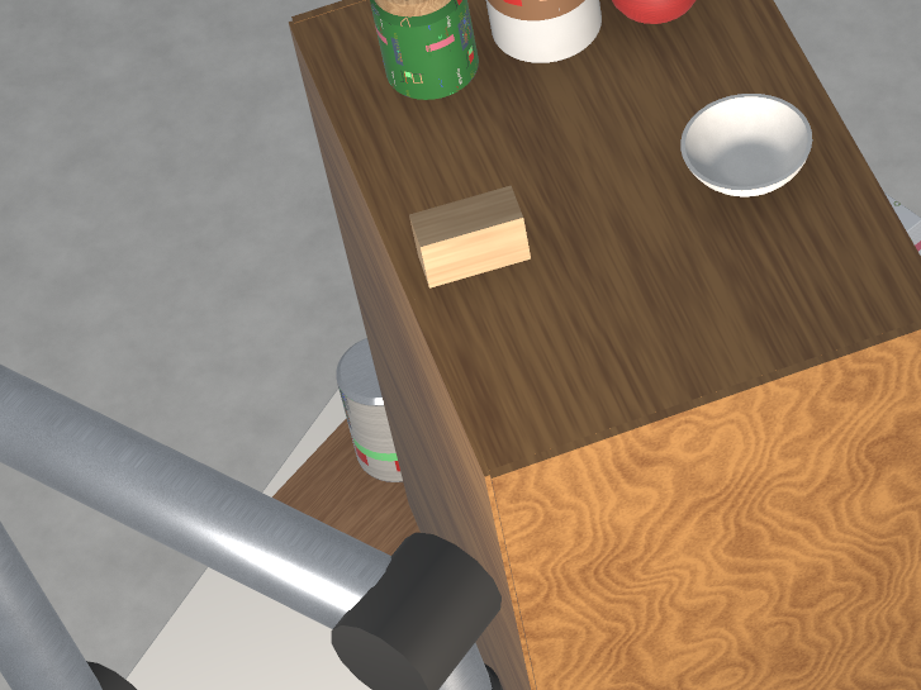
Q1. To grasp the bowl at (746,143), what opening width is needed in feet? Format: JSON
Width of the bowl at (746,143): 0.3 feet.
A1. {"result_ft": 0.3}

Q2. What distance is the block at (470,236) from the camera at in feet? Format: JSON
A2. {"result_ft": 7.5}

